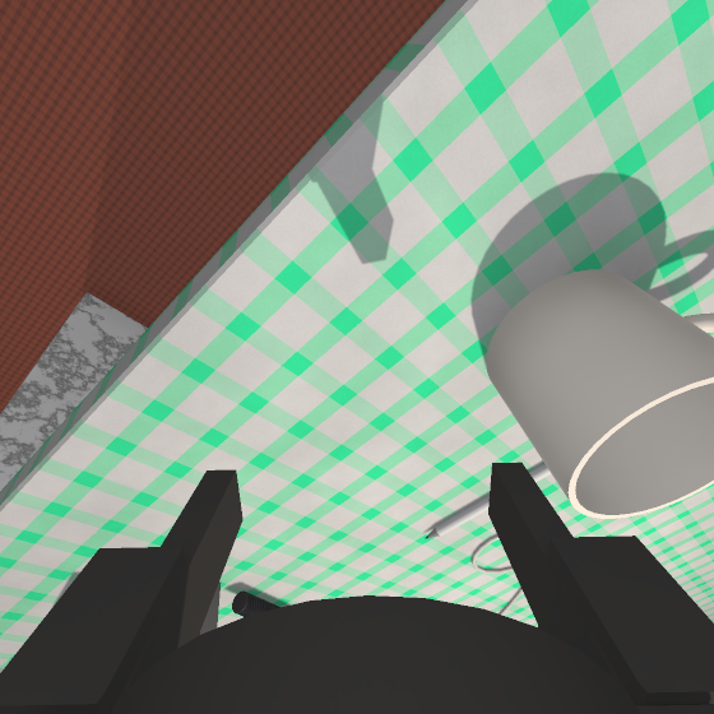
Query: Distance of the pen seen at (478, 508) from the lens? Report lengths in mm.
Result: around 310mm
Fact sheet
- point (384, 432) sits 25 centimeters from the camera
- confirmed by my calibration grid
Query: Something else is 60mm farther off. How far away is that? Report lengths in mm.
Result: 310mm
